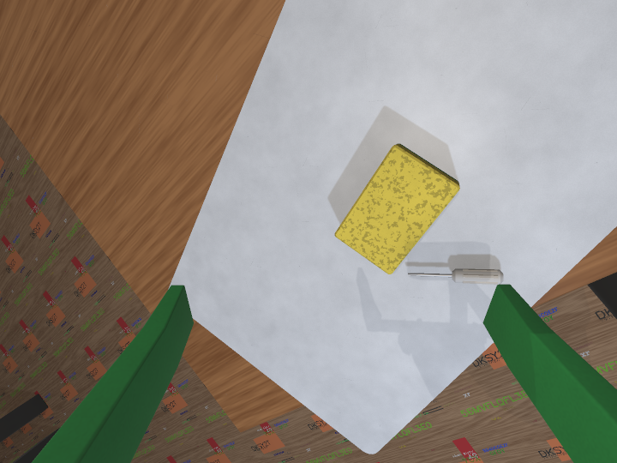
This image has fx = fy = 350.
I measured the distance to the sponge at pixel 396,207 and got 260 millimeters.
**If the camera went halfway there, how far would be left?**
130 millimeters

